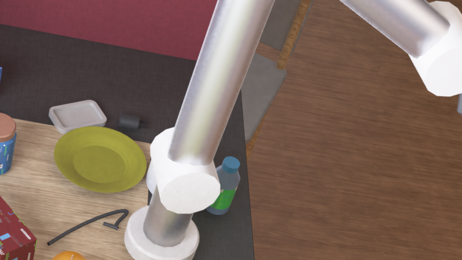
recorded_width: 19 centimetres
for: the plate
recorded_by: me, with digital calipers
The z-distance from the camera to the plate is 195 centimetres.
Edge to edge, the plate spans 19 centimetres.
